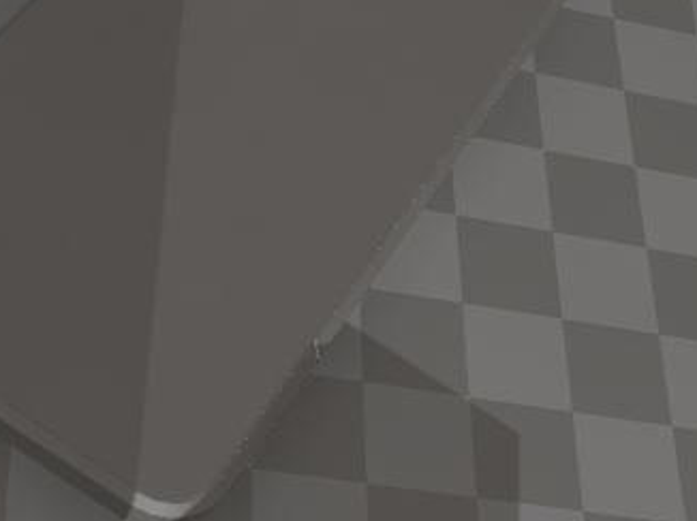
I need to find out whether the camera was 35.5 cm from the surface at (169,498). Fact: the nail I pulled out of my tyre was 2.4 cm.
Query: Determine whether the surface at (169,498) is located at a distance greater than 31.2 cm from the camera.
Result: No.
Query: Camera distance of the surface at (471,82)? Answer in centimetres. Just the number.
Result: 32.8
